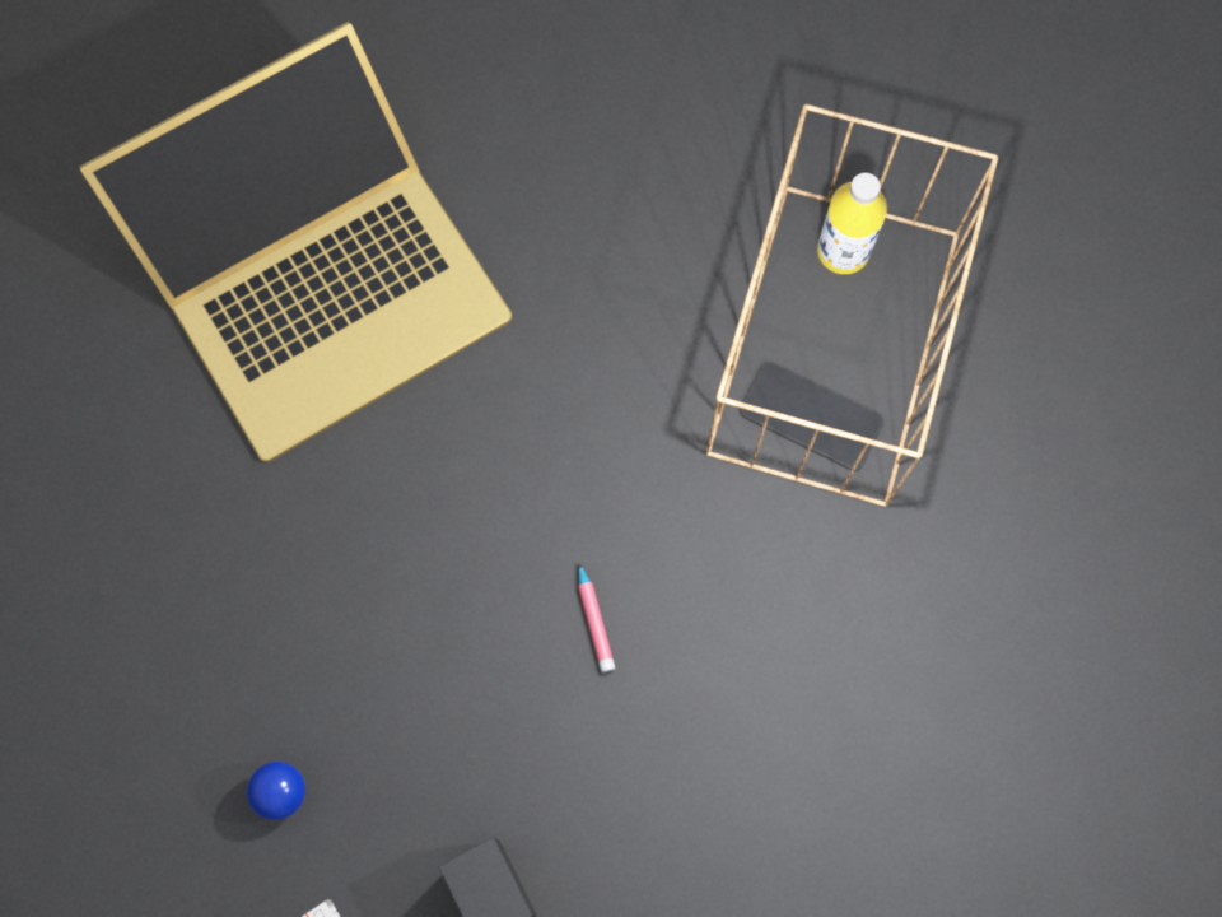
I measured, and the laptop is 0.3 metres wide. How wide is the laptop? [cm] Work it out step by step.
Real size ~ 30.0 cm (from the question)
So the width is 30.0 cm.
